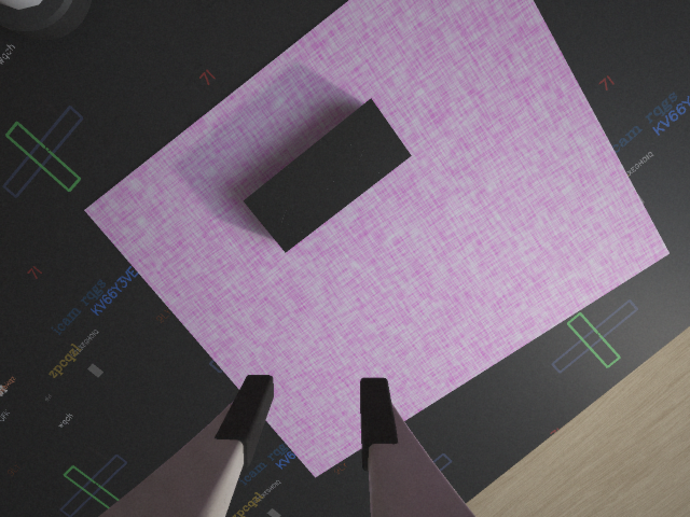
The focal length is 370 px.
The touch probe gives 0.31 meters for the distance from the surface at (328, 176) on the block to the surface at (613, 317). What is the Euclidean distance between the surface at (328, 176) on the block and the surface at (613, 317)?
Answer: 0.31 meters
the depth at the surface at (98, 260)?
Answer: 0.345 meters
